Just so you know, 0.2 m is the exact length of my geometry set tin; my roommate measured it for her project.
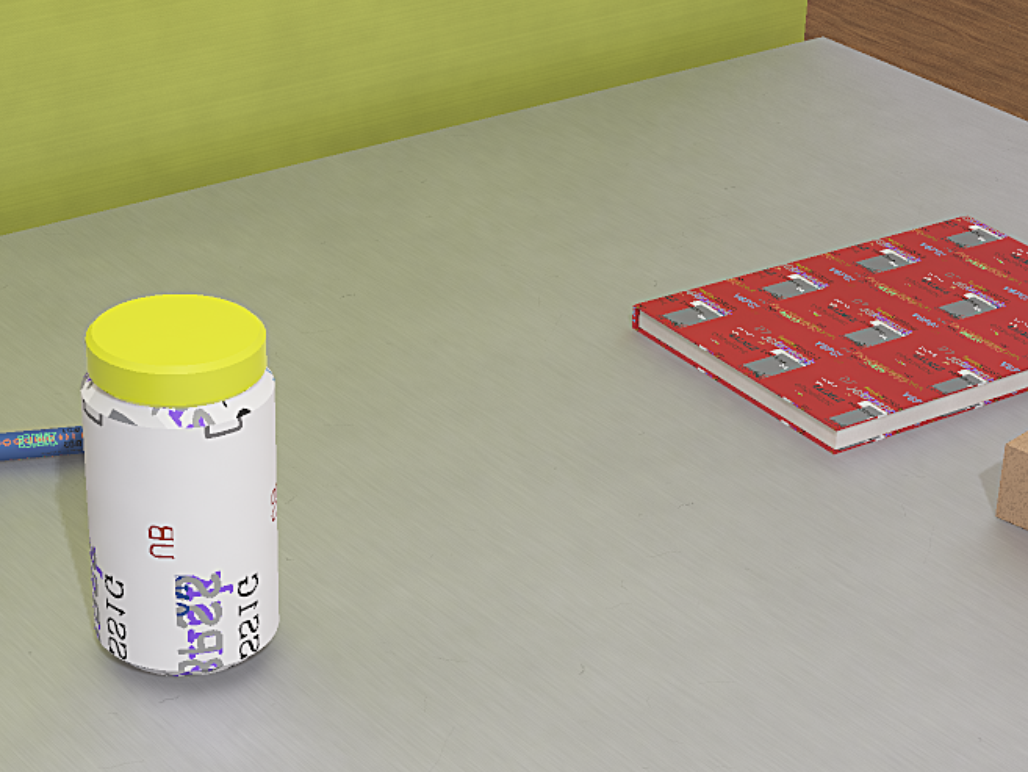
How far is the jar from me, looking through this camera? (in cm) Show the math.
Actual span ~ 12.7 cm
Opposite edges: (175, 294), (183, 675)
Apparent span = sqrt((183 - 175)**2 + (675 - 294)**2) = 381 px
Focal length ~ 2530 px
Distance = focal length * actual span / apparent span = 2530 * 12.7 / 381 = 84.3 cm
